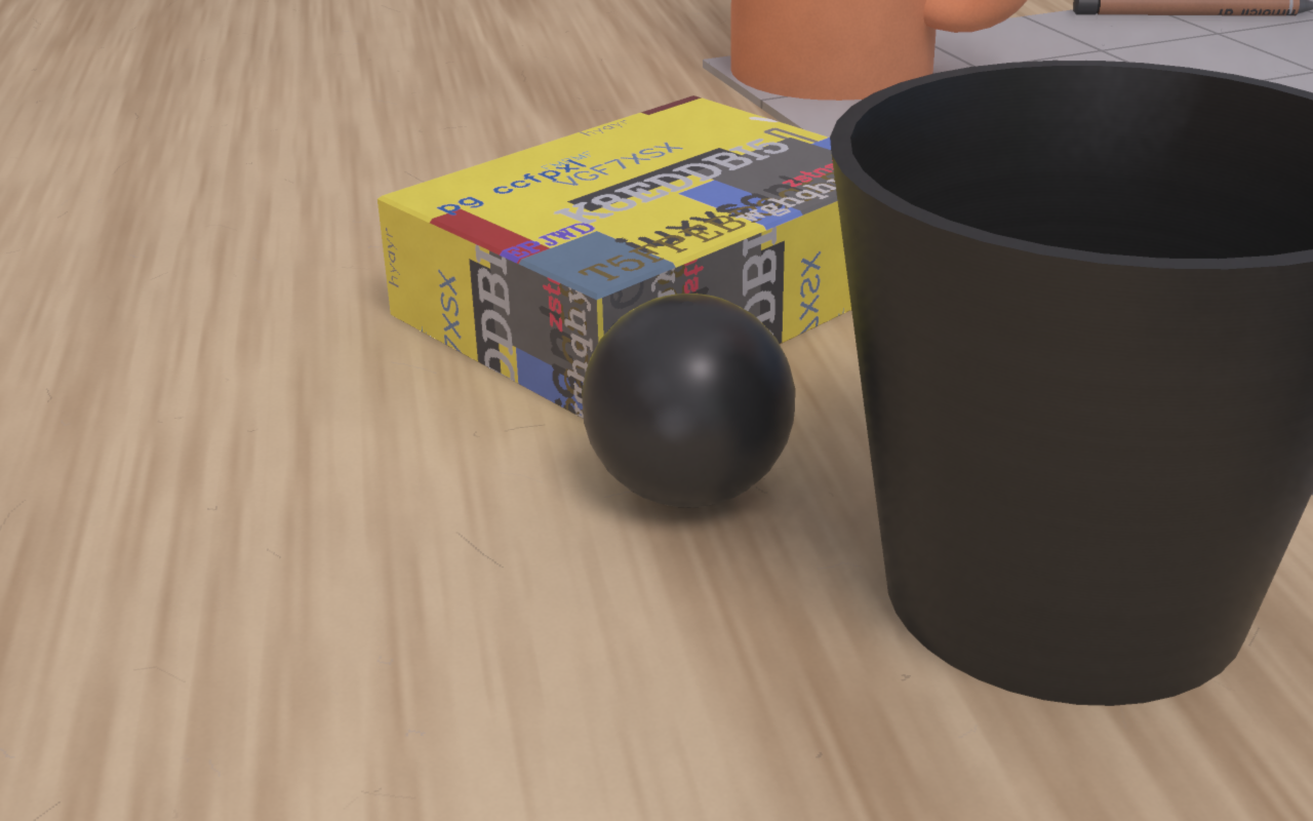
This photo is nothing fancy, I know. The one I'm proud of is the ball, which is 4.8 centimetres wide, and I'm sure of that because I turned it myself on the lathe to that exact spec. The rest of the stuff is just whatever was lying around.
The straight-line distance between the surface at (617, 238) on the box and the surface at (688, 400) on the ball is 8.7 centimetres.
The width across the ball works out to 4.8 centimetres.
